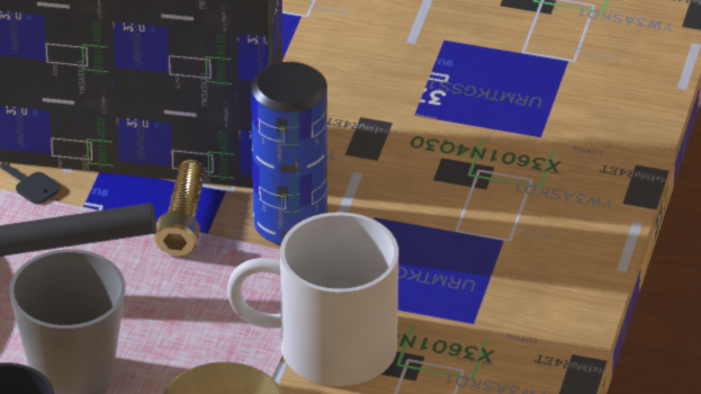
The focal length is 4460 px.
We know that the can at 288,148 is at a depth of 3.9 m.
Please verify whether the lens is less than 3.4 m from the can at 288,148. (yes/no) no
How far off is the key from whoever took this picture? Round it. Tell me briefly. It's 4.1 m away.
